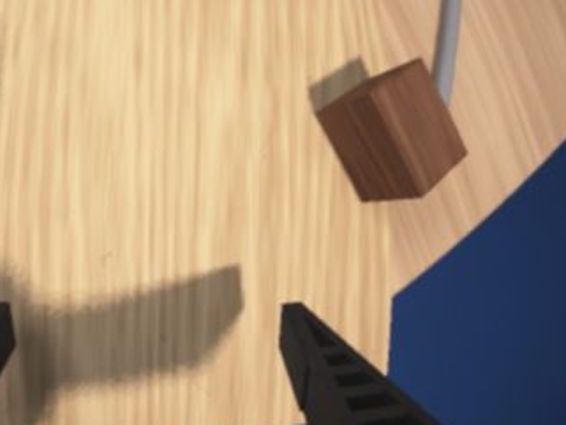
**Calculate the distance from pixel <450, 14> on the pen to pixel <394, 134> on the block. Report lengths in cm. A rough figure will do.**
10

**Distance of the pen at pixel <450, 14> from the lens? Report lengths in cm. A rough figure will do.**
21

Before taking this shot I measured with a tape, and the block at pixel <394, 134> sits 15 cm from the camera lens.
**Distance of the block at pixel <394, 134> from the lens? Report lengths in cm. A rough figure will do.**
15

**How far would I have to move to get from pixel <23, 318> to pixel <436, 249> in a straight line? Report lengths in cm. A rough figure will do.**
16

